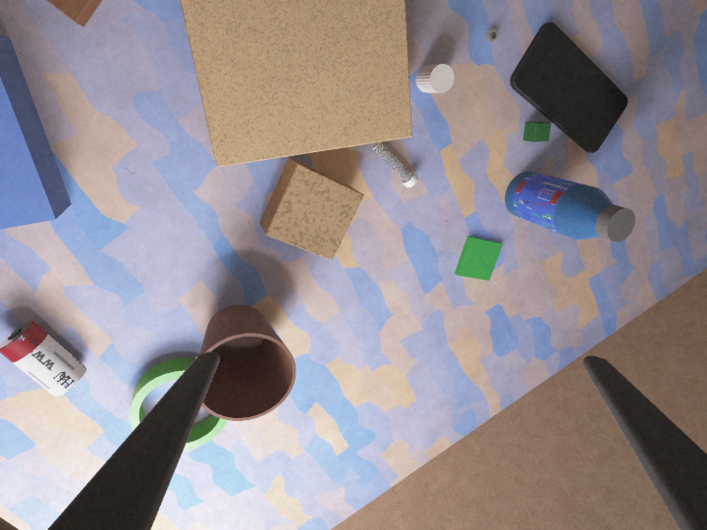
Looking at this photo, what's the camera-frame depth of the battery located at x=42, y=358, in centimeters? 38.4 centimeters
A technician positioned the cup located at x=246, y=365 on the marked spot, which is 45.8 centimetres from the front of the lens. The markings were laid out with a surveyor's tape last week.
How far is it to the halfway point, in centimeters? 22.9 centimeters
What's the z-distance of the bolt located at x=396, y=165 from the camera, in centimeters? 44.2 centimeters
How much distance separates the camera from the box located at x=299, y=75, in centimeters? 33 centimeters
